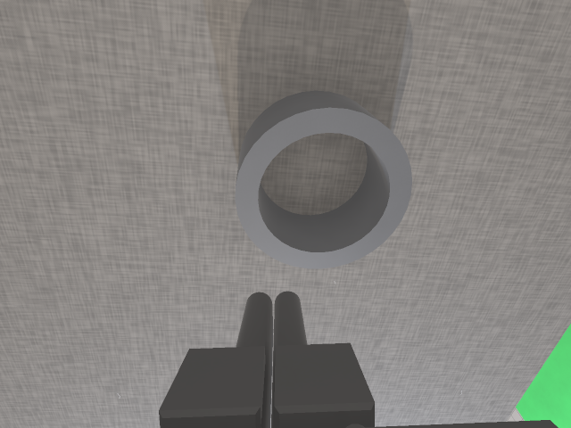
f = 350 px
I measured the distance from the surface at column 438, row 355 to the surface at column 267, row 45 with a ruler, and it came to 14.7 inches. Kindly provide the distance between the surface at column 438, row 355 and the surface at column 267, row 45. 14.7 inches
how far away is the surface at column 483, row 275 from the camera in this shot 13.7 inches
